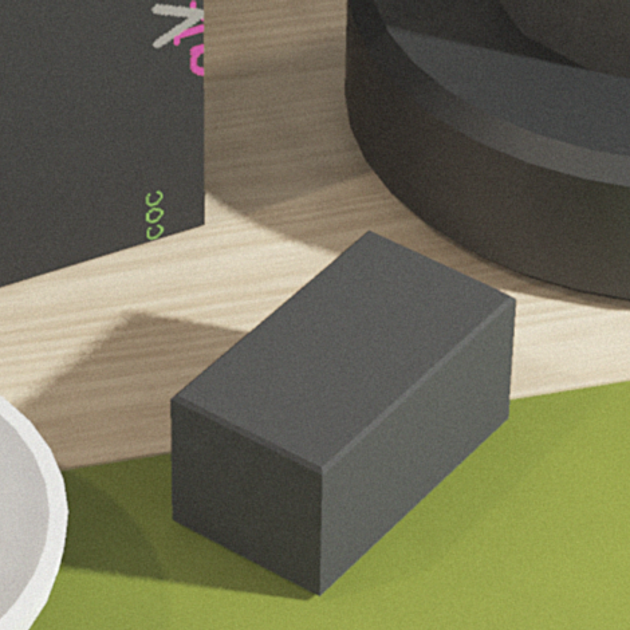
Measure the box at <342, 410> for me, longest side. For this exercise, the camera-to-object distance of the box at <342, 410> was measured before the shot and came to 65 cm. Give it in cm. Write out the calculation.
Distance from the camera = 65.0 cm (from the question)
Opposite edges: (204, 536), (475, 280)
Span in the image = sqrt((475 - 204)**2 + (536 - 280)**2) = 373 px
Focal length ~ 3590 px
Physical span = distance from the camera * span in the image / focal length = 65.0 * 373 / 3590 = 6.8 cm
